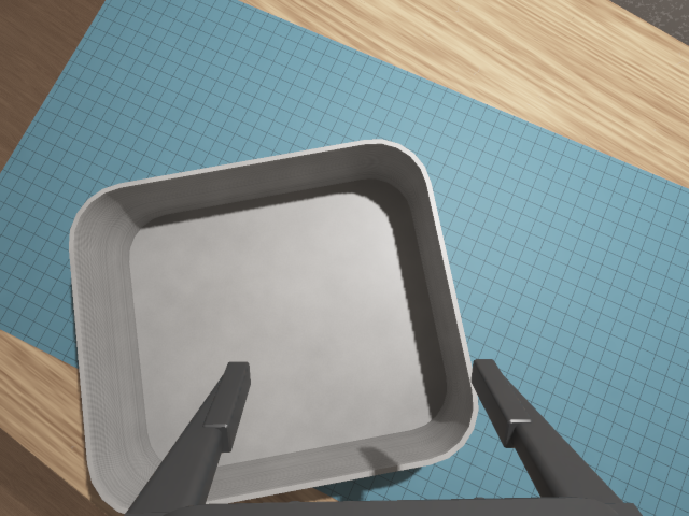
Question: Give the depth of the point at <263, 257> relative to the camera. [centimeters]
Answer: 31 centimeters

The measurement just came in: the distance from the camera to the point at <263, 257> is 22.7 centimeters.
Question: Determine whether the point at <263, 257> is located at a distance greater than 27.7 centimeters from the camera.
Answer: no

